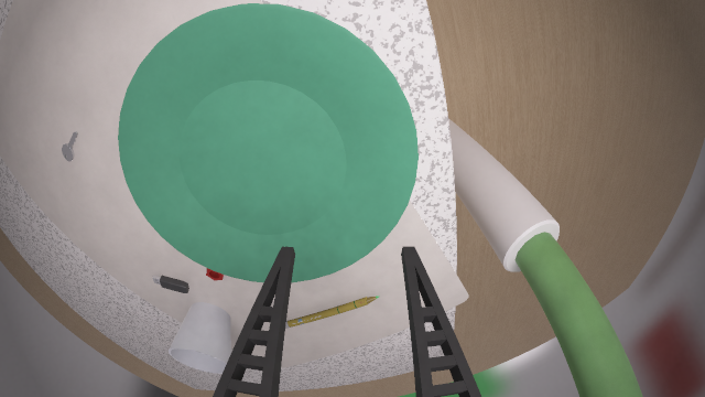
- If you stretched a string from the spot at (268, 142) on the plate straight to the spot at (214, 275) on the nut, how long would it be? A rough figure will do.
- 0.17 m.
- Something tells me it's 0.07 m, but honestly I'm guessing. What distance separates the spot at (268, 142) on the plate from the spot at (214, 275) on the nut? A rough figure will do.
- 0.17 m.
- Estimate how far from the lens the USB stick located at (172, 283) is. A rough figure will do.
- 0.26 m.
